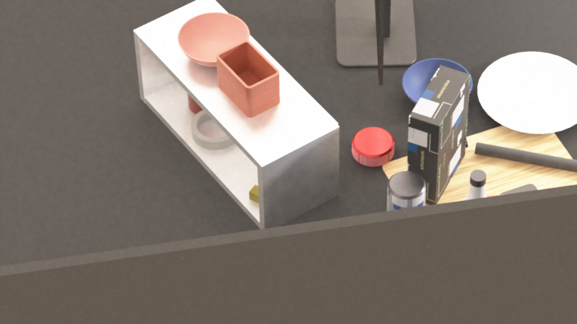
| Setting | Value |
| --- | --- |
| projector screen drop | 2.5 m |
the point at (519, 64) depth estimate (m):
4.26
